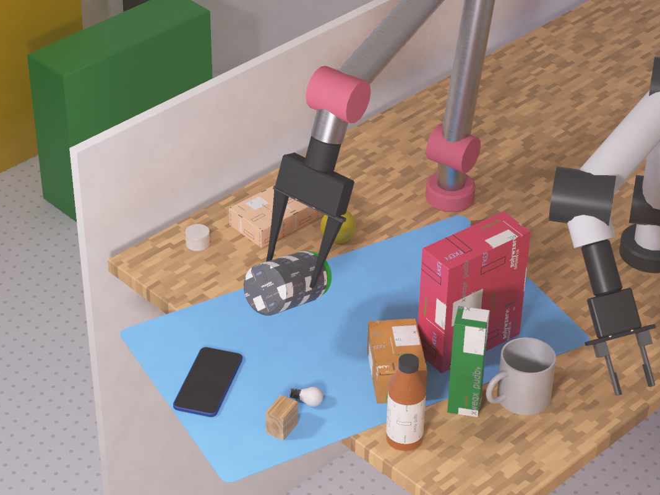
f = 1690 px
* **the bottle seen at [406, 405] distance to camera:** 2.49 m
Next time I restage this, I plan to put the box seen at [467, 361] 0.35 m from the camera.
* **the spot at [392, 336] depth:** 2.66 m
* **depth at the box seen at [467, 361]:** 2.54 m
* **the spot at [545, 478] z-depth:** 2.51 m
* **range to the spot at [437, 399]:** 2.64 m
